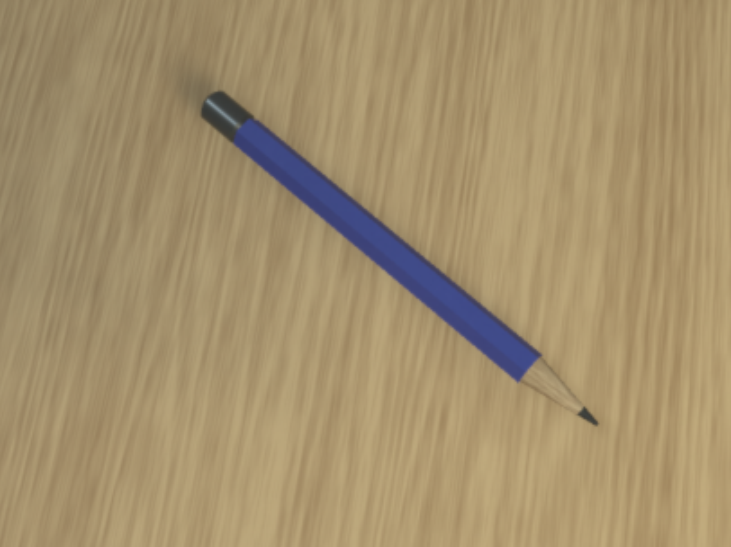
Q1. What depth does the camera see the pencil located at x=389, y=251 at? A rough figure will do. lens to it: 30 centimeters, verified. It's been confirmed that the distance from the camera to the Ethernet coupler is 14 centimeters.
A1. 30 centimeters

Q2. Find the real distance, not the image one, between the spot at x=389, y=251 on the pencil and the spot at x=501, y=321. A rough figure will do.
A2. approximately 4 centimeters

